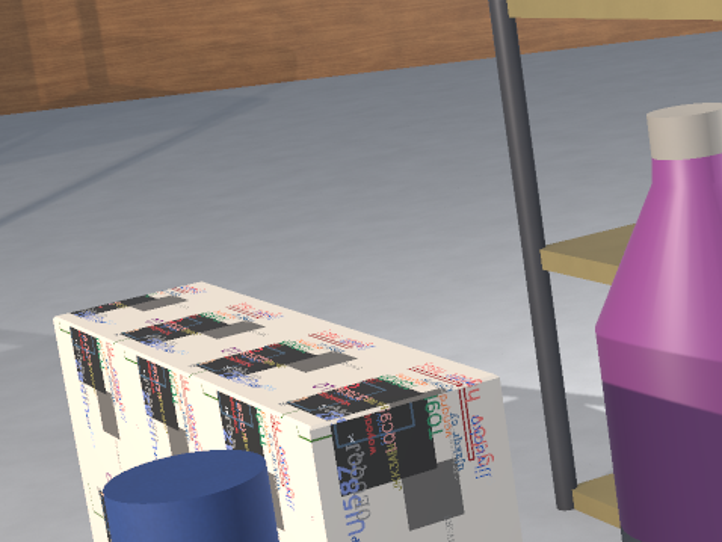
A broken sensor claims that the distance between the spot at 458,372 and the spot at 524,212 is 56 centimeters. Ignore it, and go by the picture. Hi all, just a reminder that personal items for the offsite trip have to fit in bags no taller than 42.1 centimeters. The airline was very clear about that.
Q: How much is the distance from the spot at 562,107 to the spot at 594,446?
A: Approximately 182.7 centimeters.
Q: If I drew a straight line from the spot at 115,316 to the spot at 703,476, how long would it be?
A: Estimated: 22.7 centimeters.
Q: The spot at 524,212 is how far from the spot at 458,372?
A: 73.6 centimeters
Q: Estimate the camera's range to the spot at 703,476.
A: Around 72 centimeters.
